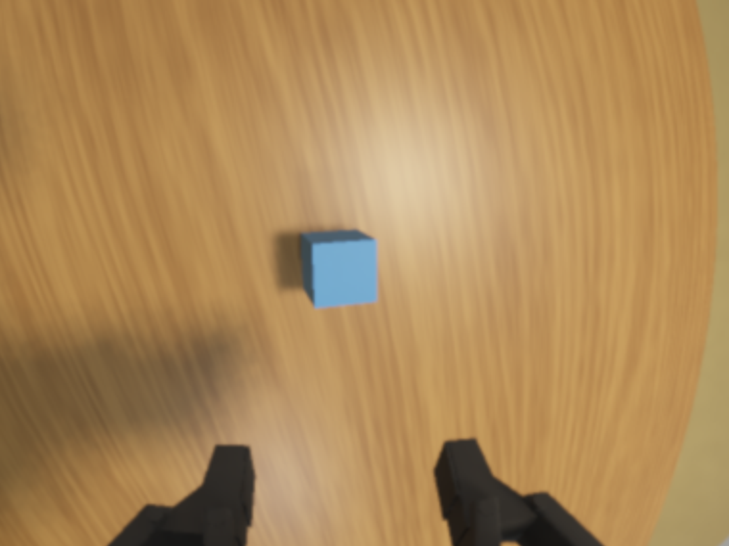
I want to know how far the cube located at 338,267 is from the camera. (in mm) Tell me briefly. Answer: Somewhere near 189mm.
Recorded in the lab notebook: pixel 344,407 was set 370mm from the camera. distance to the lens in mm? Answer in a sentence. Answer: I'll go with the given 370mm.
